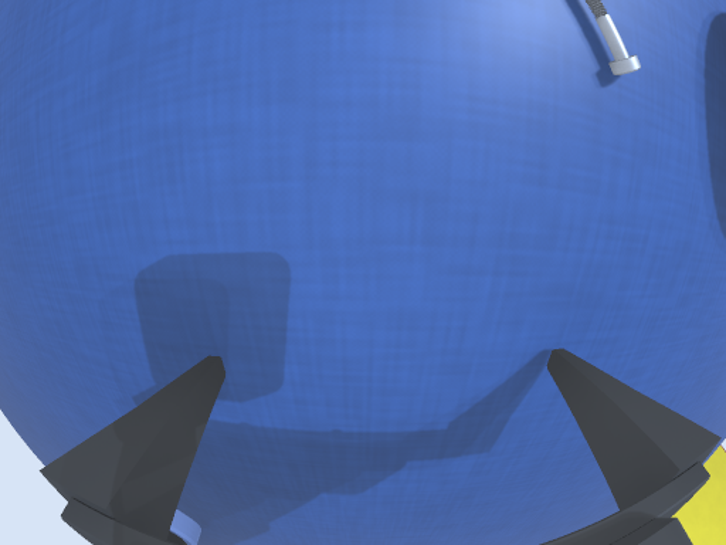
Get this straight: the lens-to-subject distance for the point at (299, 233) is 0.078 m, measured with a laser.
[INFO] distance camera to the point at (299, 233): 0.078 m
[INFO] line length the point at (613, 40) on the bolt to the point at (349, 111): 0.076 m
